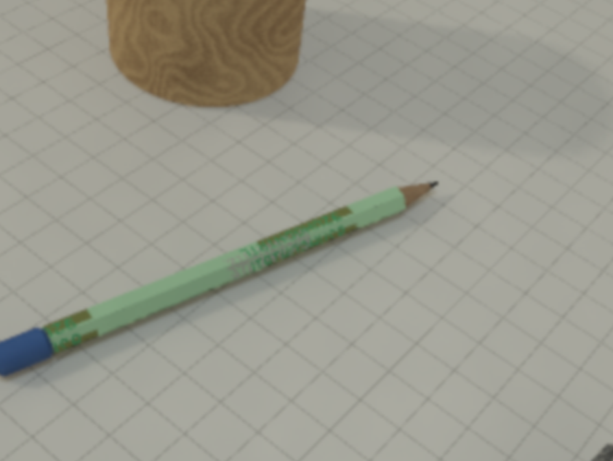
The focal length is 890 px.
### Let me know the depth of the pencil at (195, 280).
7.9 inches

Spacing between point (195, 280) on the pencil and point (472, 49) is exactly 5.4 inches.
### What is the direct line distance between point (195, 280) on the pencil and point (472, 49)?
5.4 inches

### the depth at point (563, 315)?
8.6 inches

